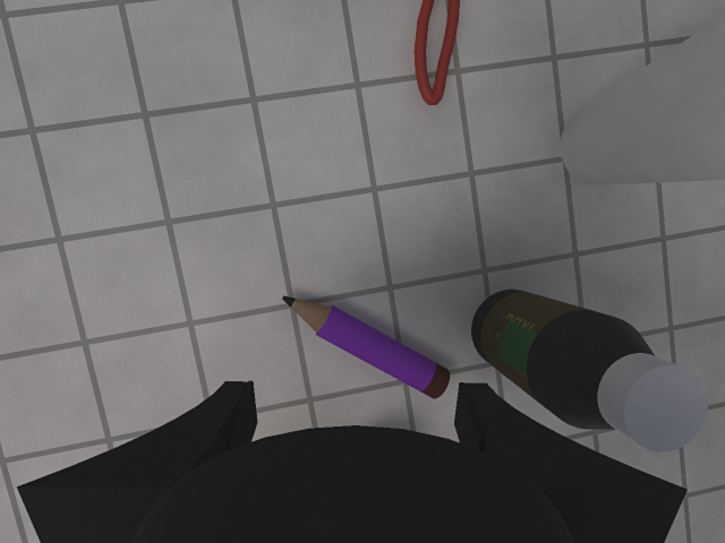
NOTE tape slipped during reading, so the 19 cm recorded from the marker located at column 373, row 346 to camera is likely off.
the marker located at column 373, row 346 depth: 21.8 cm
